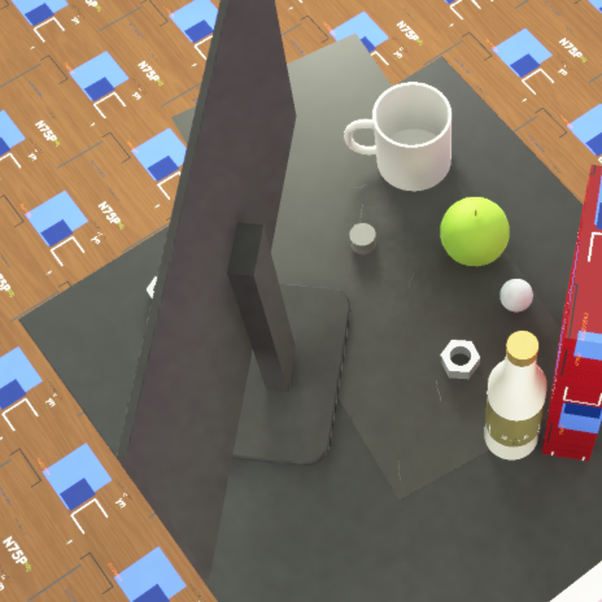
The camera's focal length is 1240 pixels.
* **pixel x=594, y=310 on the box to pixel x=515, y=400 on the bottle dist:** 15.7 centimeters.
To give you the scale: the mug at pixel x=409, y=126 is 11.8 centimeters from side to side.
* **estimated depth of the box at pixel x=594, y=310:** 110.8 centimeters.
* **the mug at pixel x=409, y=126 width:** 11.8 centimeters.
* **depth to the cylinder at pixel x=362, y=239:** 145 centimeters.
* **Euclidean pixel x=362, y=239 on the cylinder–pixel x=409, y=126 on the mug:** 17.6 centimeters.
